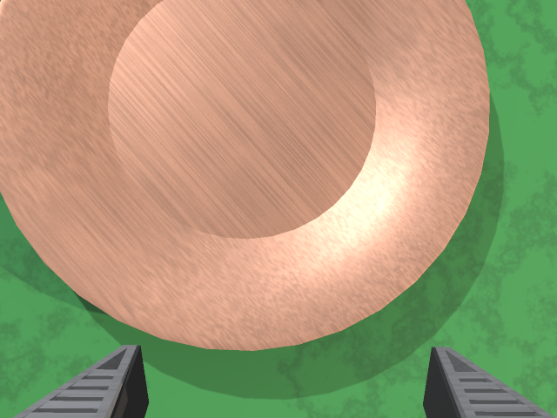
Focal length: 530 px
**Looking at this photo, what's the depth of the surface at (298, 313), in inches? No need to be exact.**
9

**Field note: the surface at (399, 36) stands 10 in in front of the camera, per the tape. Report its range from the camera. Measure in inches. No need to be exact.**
10

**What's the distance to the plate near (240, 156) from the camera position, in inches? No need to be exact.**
10

